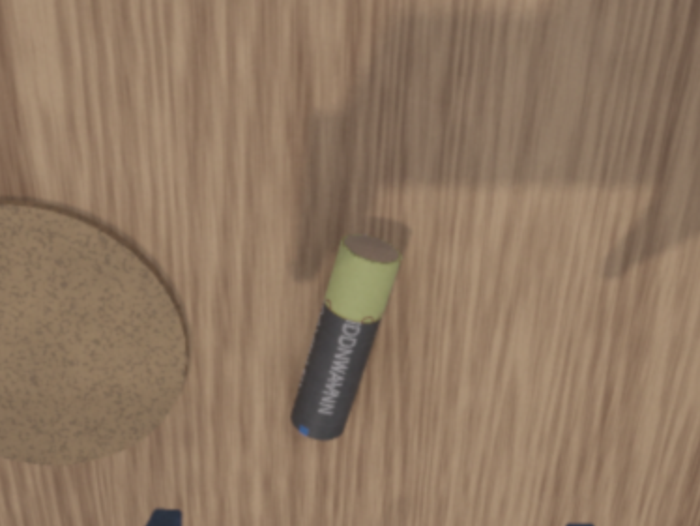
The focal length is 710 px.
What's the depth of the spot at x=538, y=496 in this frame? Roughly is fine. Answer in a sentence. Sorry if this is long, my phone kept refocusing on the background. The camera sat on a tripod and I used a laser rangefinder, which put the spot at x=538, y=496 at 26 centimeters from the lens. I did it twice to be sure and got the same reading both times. The camera depth at the spot at x=538, y=496 is 26 centimeters.
